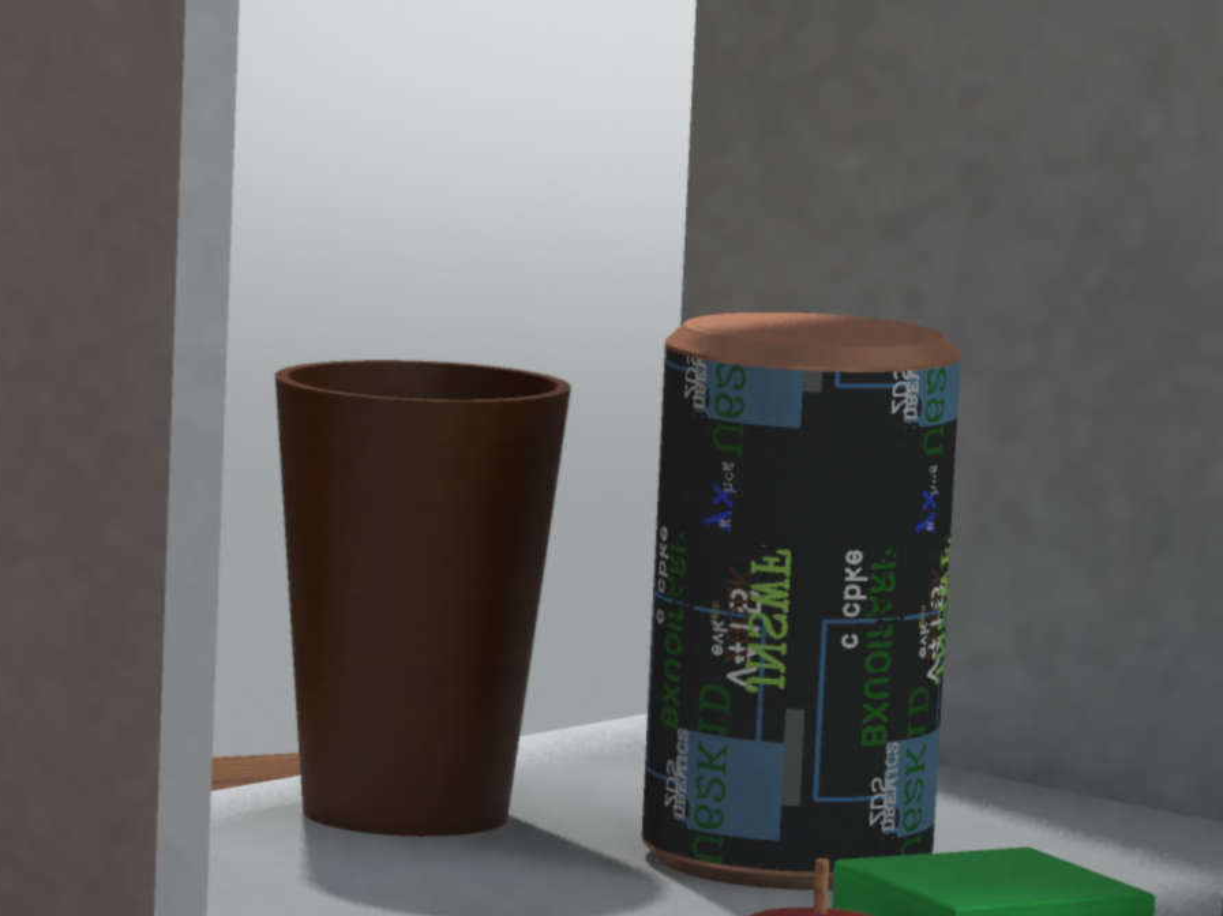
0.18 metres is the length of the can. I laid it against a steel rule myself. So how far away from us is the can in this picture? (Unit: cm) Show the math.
Real size = 18.0 cm (as stated)
Opposite edges: (787, 887), (814, 314)
Apparent size = sqrt((814 - 787)**2 + (887 - 314)**2) = 574 px
Focal length ~ 6290 px
Depth = focal length * real size / apparent size = 6290 * 18.0 / 574 = 197.2 cm
